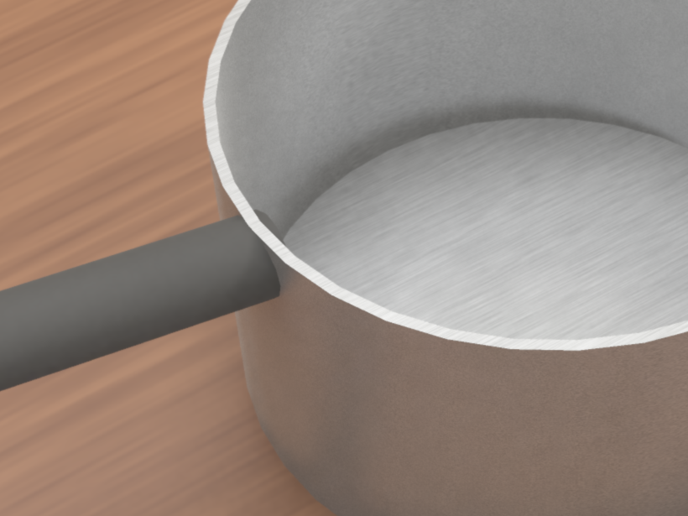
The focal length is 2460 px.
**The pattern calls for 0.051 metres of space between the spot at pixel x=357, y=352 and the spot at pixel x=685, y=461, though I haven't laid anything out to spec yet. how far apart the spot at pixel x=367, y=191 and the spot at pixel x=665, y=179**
Roughly 0.086 metres

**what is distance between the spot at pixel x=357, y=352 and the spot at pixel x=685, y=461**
Roughly 0.085 metres

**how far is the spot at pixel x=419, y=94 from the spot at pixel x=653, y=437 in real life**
Roughly 0.167 metres

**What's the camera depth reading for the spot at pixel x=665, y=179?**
Roughly 0.708 metres

